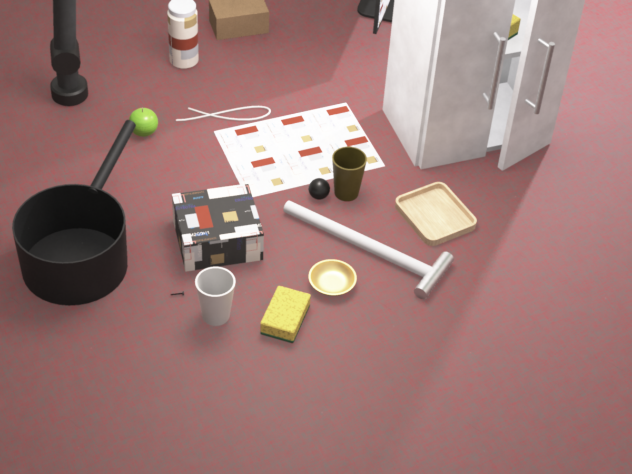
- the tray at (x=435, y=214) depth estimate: 2.5 m
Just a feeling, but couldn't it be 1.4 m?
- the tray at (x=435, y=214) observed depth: 2.5 m
